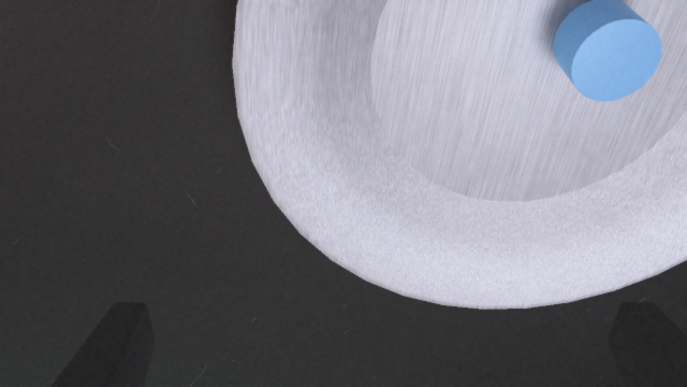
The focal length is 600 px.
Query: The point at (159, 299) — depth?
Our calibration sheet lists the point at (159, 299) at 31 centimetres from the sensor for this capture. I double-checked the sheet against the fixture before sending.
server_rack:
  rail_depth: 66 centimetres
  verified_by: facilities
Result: The depth is 31 centimetres.
